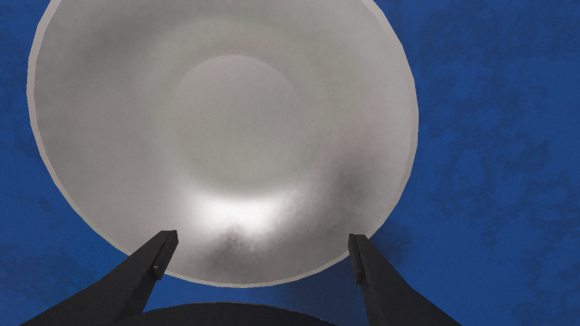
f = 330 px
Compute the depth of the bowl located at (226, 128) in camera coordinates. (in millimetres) 191 millimetres
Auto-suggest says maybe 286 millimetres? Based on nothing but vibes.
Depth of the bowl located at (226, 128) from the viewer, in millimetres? 191 millimetres
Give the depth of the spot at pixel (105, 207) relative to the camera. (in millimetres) 182 millimetres
